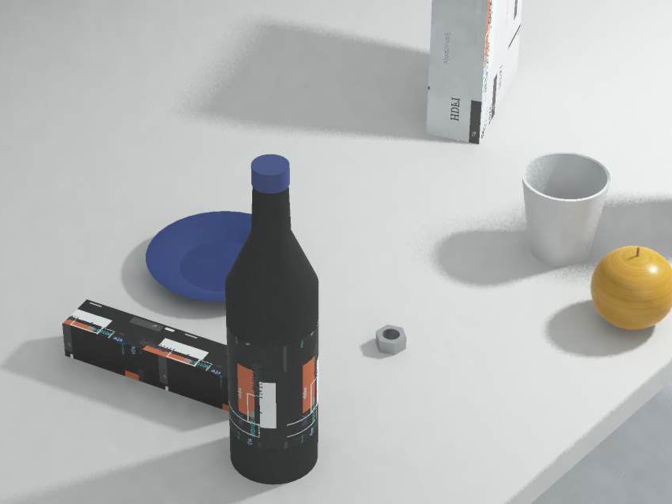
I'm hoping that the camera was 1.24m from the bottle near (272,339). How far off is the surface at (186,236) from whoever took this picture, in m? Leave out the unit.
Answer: 1.93
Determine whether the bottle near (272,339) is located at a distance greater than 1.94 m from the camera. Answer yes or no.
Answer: no
